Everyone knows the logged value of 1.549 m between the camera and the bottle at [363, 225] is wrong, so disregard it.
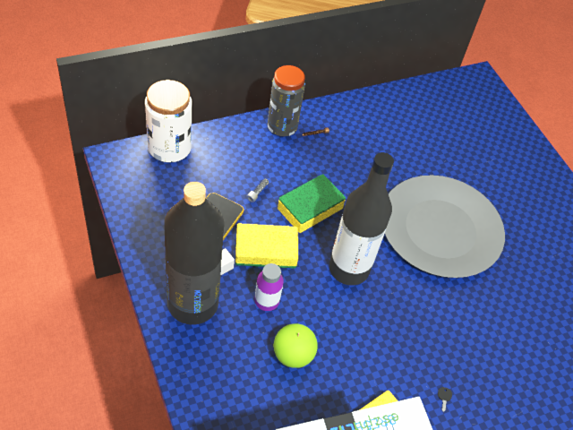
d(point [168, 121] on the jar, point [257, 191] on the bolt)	0.212 m.
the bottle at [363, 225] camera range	1.212 m.
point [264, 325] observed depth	1.29 m.
